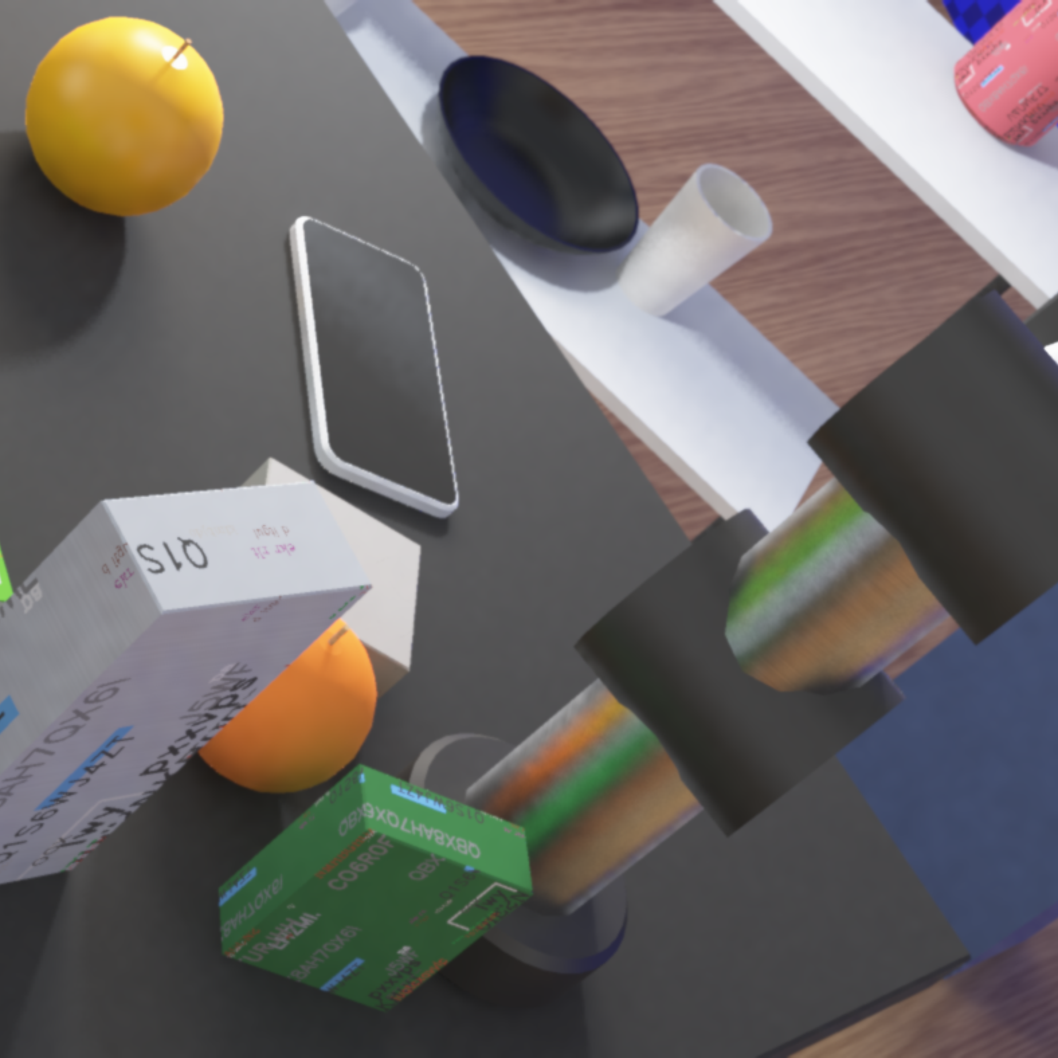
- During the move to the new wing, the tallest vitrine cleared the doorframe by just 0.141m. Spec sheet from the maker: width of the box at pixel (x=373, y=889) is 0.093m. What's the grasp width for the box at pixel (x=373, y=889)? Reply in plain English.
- Measured across, the box at pixel (x=373, y=889) comes to 0.093m.
